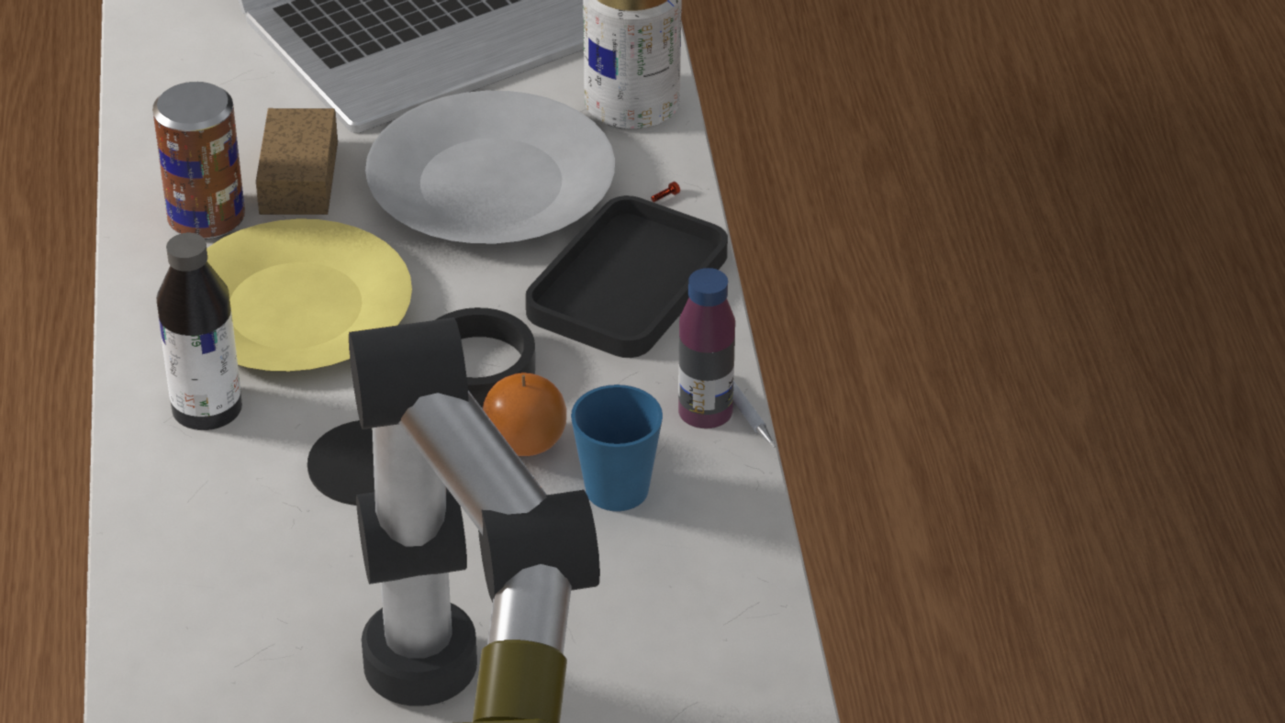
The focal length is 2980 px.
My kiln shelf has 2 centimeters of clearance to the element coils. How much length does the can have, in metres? About 0.13 m
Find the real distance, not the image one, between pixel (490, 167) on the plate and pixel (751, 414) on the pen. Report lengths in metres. About 0.39 m
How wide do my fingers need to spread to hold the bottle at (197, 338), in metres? About 0.05 m
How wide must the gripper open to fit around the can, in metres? About 0.07 m
